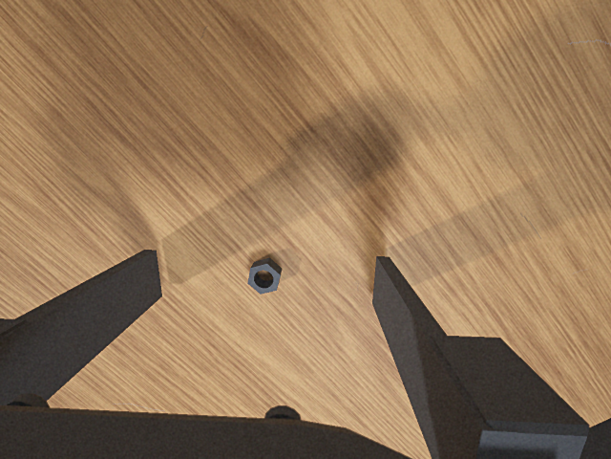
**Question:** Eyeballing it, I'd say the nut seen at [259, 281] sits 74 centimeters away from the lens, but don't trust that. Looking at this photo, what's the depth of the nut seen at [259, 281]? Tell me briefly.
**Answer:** Relative to the camera, the nut seen at [259, 281] sits at a depth of 11.9 centimeters.

